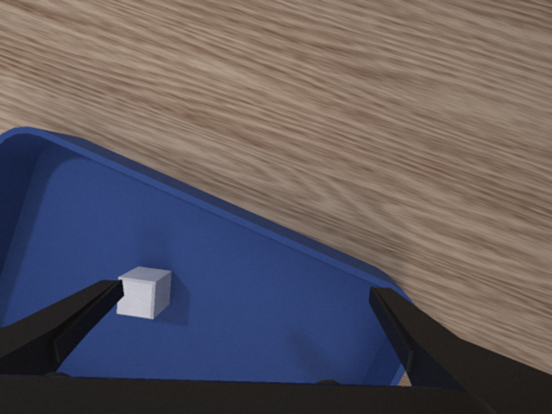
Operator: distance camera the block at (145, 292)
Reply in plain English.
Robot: It's about 16.3 centimeters away.
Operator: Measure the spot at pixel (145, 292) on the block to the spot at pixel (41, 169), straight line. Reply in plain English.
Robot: Close to 11.3 centimeters.
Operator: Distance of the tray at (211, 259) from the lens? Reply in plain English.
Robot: Maybe 18.1 centimeters.
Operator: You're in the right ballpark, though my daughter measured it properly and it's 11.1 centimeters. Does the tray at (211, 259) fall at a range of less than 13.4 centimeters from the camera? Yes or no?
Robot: Yes
